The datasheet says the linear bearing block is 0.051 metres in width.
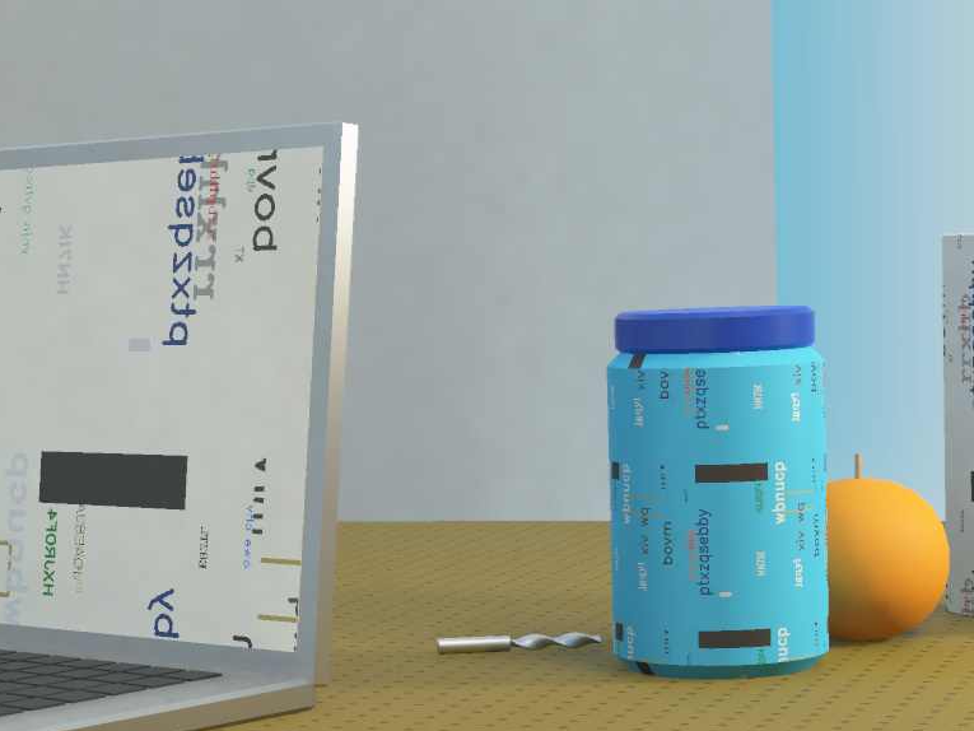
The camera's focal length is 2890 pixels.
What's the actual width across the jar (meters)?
0.079

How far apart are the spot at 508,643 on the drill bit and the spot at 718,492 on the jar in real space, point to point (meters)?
0.137

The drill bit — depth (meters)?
1.165

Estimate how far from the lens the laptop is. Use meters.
1.156

